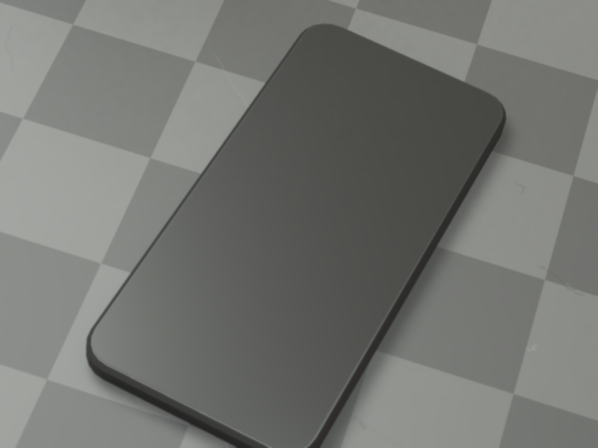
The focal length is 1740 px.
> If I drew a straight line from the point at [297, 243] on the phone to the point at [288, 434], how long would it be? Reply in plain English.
I get 6.8 cm.
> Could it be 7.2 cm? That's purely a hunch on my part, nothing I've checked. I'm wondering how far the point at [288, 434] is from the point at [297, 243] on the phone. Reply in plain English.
Straight line: 6.8 cm.
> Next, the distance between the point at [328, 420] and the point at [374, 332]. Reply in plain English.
Around 3.4 cm, point to point.
